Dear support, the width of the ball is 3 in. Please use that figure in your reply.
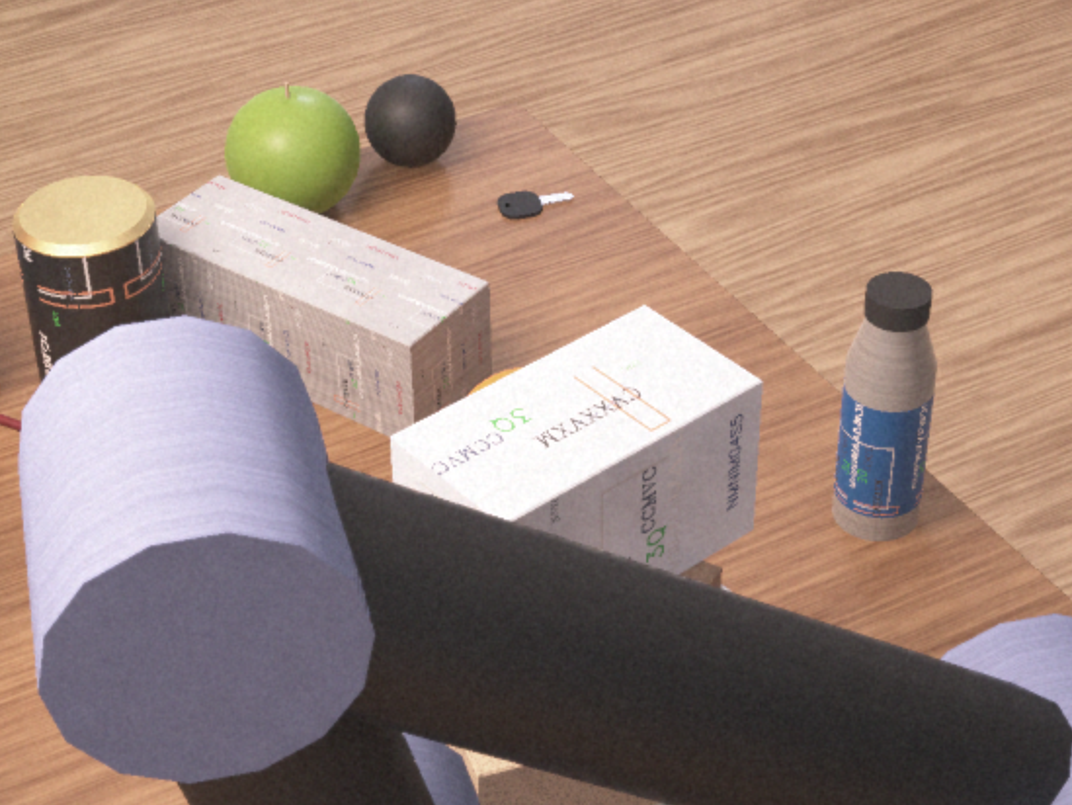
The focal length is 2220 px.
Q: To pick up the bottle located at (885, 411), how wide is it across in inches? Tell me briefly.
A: 2.2 in wide.
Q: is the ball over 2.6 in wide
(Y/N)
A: Y
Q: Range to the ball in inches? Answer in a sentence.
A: The depth is 72.4 in.
